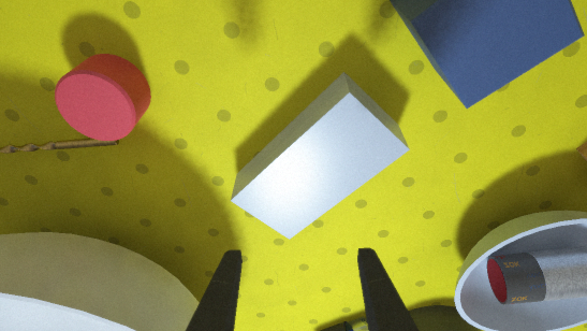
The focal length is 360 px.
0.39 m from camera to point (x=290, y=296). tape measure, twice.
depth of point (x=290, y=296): 0.39 m
